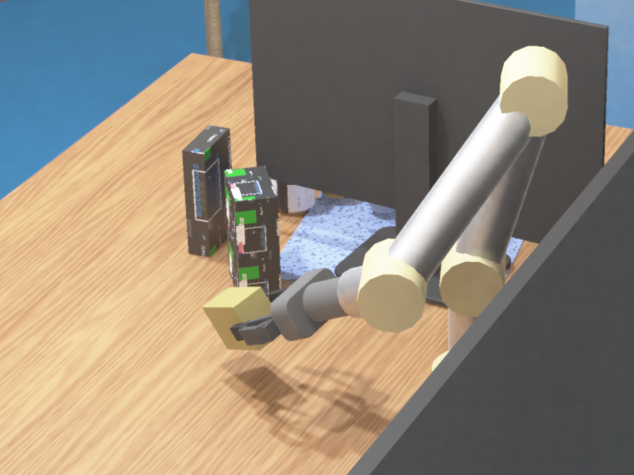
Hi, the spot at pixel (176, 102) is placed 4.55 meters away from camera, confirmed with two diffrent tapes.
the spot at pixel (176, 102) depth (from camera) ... 4.55 meters
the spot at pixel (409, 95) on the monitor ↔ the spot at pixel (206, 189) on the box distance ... 0.41 meters
